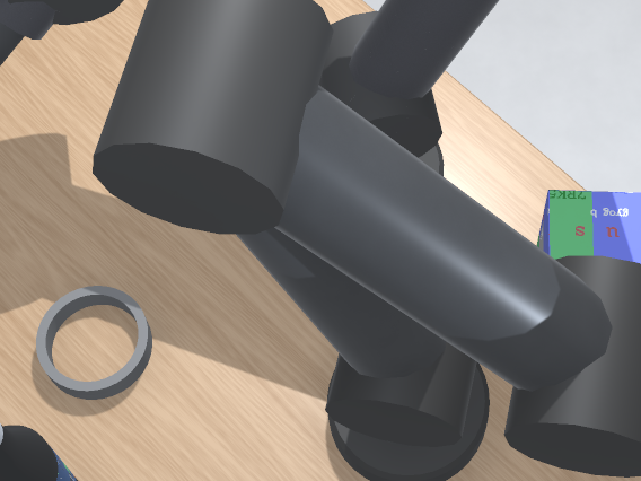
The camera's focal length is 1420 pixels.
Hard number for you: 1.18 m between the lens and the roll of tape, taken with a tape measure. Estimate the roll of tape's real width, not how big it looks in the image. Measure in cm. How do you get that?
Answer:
Distance from the camera = 118.0 cm (given)
Endpoints: (42, 368), (144, 317)
Span in the image = sqrt((144 - 42)^2 + (368 - 317)^2) = 114 px
Actual span = distance from the camera * span in the image / focal length = 118.0 * 114 / 1420 = 9.5 cm
